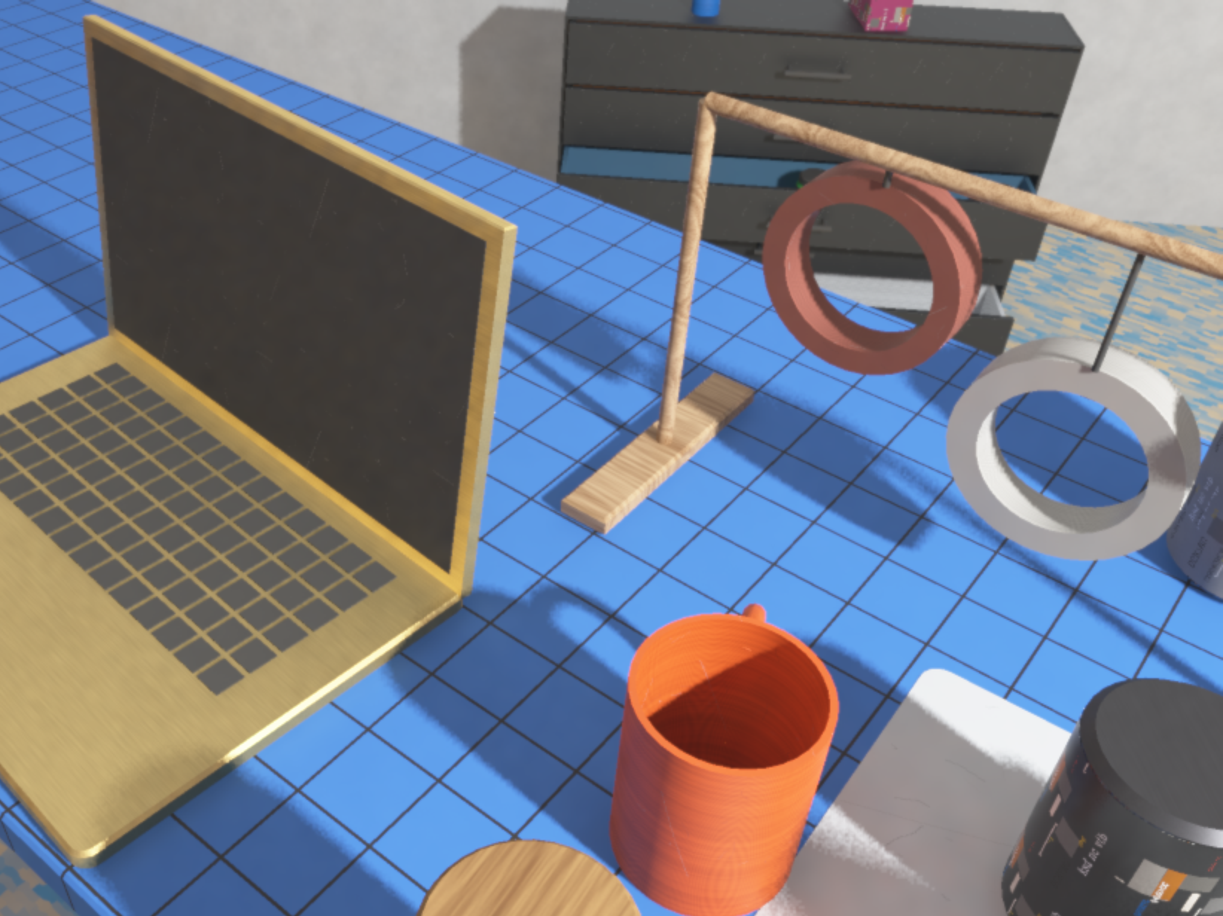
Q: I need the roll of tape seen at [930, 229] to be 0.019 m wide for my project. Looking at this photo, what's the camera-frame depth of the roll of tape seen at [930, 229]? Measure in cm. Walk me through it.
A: Actual size ~ 10.4 cm
Edges: (765, 236), (974, 306)
Size in pixels = sqrt((974 - 765)**2 + (306 - 236)**2) = 220 px
Focal length ~ 1230 px
Depth = focal length * actual size / size in pixels = 1230 * 10.4 / 220 = 58.1 cm
